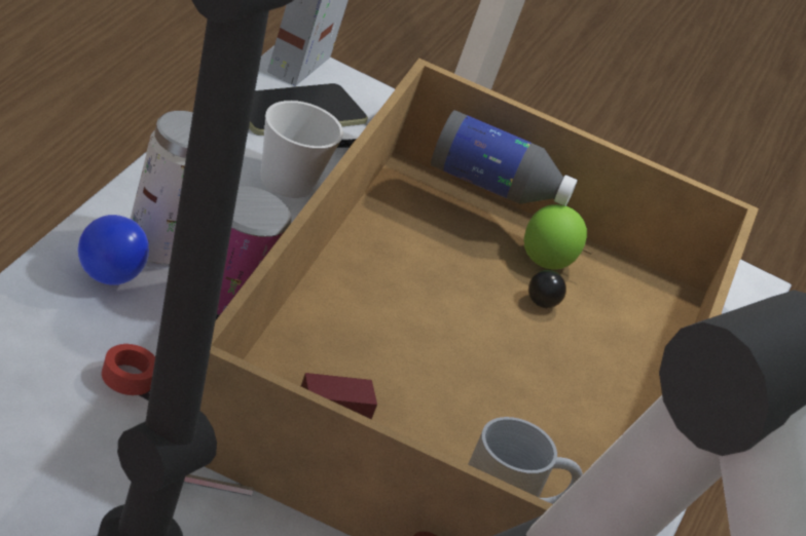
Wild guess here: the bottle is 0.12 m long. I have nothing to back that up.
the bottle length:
0.15 m.
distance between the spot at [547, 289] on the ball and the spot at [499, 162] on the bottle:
0.15 m.
